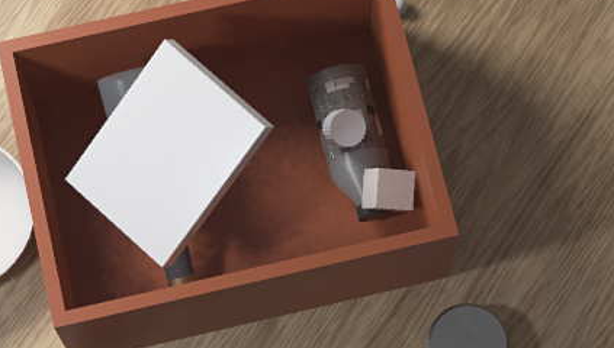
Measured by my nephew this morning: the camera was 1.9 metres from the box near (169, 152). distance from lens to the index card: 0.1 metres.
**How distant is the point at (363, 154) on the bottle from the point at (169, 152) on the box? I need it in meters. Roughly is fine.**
0.2 metres

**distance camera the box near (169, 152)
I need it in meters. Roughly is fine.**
1.9 metres

